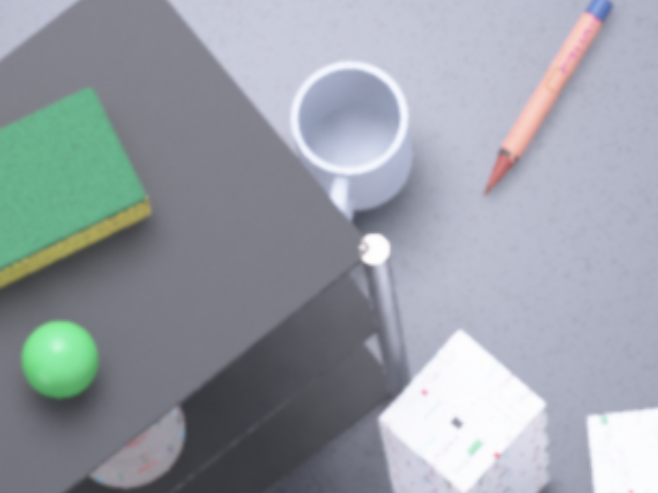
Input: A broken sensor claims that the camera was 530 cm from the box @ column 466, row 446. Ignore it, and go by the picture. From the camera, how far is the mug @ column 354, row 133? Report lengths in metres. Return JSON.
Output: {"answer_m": 2.93}
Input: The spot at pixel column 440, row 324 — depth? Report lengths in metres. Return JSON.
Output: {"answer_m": 2.9}
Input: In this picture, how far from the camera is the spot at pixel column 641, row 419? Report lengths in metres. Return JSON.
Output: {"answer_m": 2.85}
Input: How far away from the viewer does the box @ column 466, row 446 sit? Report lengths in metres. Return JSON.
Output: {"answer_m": 2.67}
